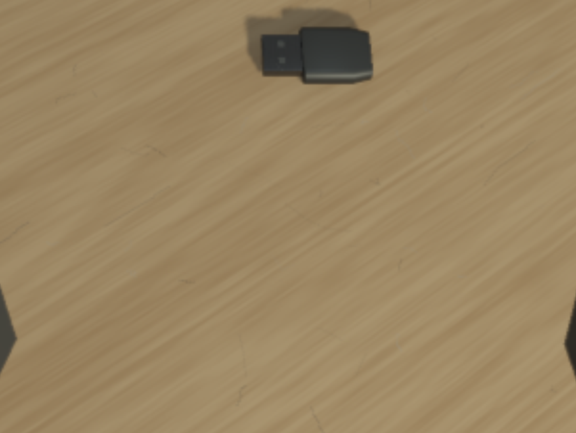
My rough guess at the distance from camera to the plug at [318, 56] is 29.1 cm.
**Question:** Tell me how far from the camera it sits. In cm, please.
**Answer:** 22.7

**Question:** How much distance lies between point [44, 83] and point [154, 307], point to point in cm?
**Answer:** 7.3

